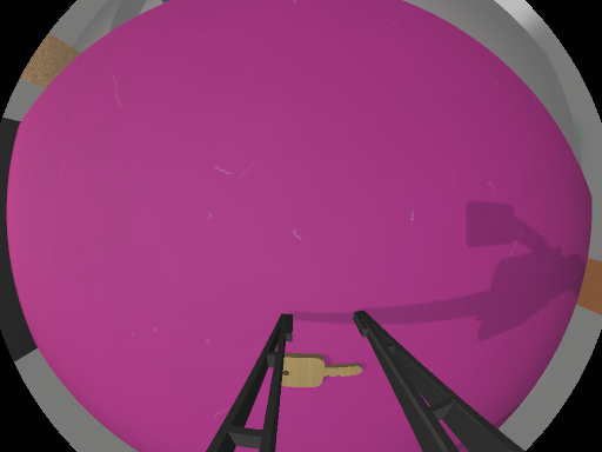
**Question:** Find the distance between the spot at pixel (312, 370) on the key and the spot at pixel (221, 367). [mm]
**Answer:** 53

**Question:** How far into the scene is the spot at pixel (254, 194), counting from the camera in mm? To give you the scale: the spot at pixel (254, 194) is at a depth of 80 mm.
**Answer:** 80

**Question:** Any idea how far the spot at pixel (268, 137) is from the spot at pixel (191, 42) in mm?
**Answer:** 96

